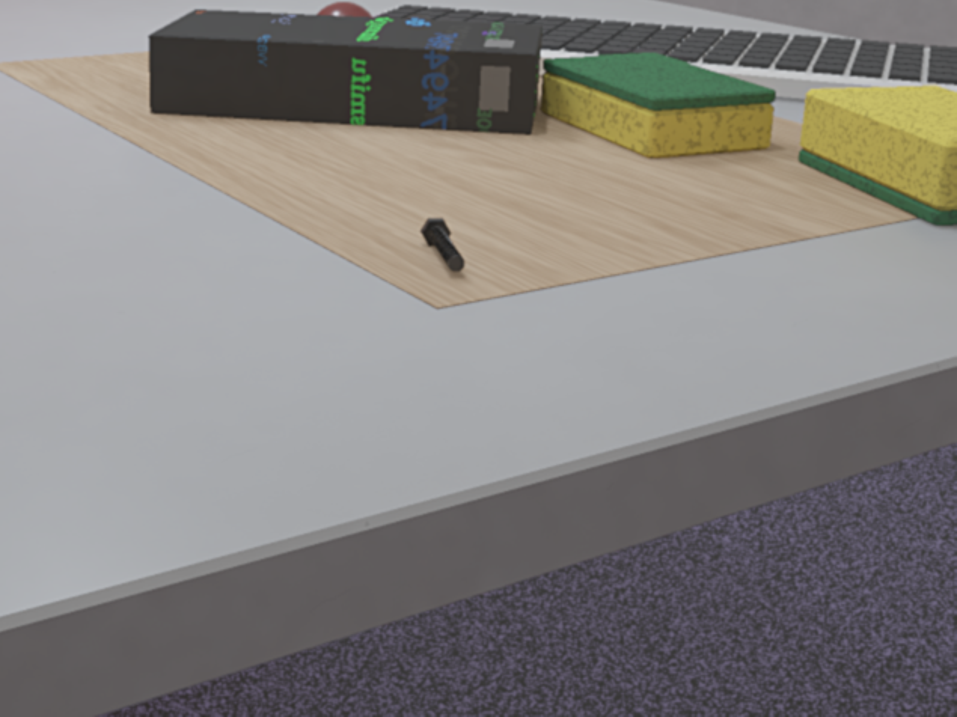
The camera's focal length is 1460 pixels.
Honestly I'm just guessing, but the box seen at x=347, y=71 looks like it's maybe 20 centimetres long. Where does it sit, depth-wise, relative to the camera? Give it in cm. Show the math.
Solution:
Real size ~ 18.4 cm
Edges: (150, 62), (538, 80)
Size in the image = sqrt((538 - 150)**2 + (80 - 62)**2) = 388 px
Distance from the camera = focal length * real size / size in the image = 1460 * 18.4 / 388 = 69.2 cm
